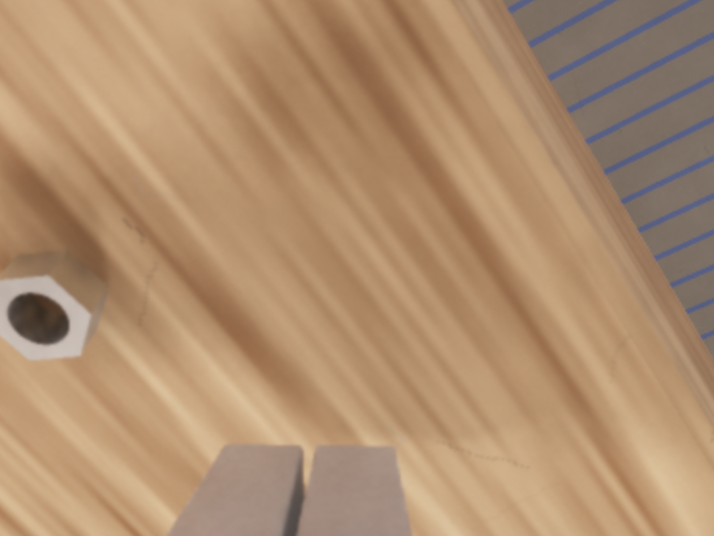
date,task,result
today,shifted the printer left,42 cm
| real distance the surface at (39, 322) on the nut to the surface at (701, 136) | 74.5 cm |
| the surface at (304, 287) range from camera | 9.7 cm |
